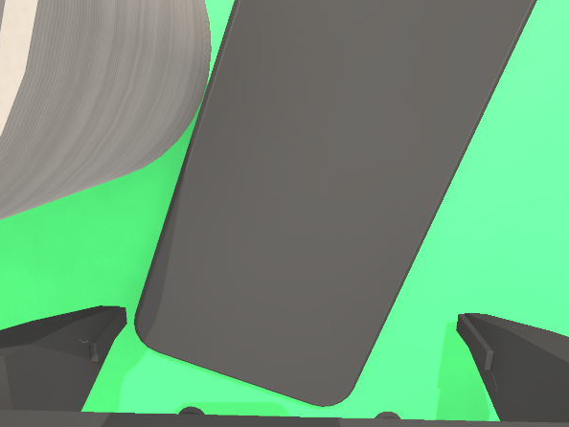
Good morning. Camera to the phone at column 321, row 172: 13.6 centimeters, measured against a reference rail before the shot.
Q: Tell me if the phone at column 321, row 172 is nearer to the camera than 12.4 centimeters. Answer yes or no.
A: No.
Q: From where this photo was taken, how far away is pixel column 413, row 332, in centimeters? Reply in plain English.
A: 15.9 centimeters.
